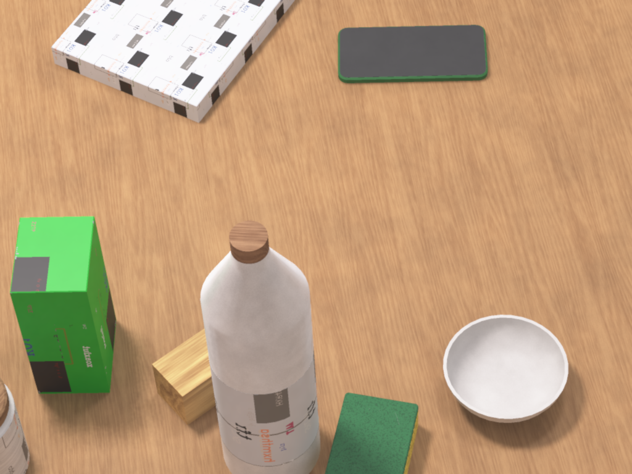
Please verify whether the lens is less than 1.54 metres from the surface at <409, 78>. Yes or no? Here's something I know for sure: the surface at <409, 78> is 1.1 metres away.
Yes

